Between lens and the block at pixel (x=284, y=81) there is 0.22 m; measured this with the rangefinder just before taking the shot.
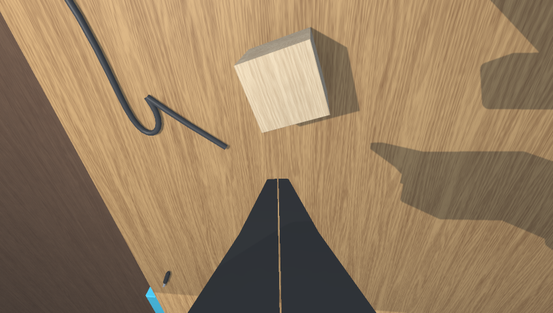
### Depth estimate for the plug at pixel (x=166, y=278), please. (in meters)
0.51

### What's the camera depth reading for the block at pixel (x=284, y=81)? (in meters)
0.22

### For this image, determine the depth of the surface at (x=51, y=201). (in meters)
1.8

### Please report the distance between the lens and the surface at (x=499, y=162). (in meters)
0.31

